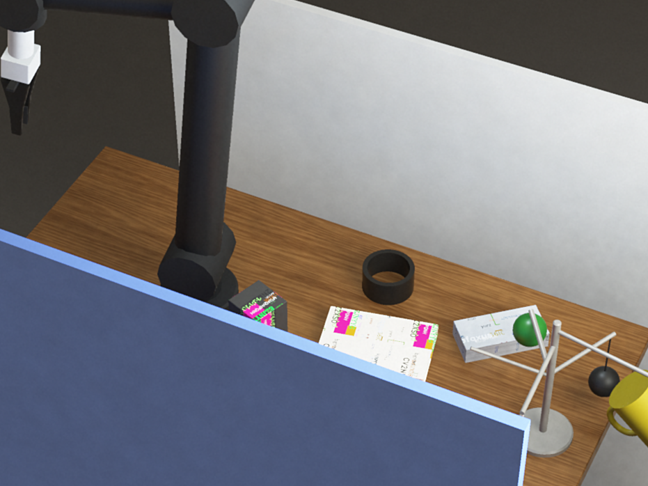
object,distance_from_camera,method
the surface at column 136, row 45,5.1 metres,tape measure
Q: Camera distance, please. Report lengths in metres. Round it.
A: 5.1
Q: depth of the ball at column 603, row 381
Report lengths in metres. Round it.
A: 2.9
